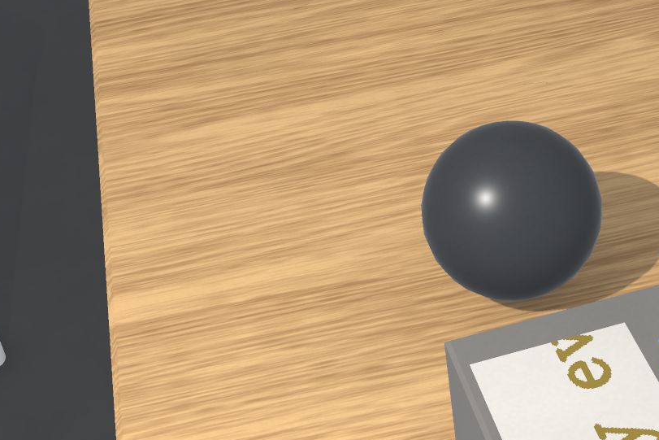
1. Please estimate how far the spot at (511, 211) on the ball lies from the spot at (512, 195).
0.3 centimeters
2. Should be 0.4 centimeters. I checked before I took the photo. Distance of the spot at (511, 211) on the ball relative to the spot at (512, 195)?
0.4 centimeters
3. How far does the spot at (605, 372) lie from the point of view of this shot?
27.3 centimeters
